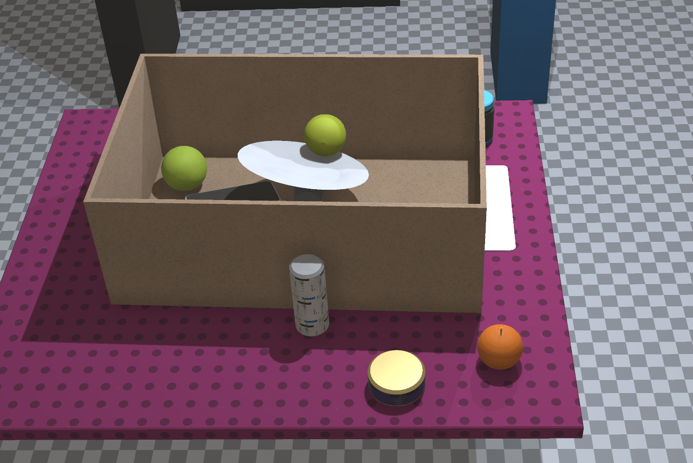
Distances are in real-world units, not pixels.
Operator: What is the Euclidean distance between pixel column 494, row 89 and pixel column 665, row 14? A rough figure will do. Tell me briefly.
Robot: Looks like 0.7 m.
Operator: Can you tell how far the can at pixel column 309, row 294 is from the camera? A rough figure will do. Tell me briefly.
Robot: 1.7 m.
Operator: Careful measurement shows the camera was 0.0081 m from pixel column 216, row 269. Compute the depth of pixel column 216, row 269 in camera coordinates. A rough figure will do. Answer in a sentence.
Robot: About 1.7 m, going by the photo. Is 0.0081 m a typo?
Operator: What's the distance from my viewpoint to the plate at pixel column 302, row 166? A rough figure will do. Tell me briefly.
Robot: Estimated at 1.9 m.
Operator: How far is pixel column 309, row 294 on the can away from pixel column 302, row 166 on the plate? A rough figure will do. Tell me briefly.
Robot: About 0.3 m apart.
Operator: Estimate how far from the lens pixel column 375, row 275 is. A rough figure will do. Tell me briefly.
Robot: About 1.7 m from the camera.
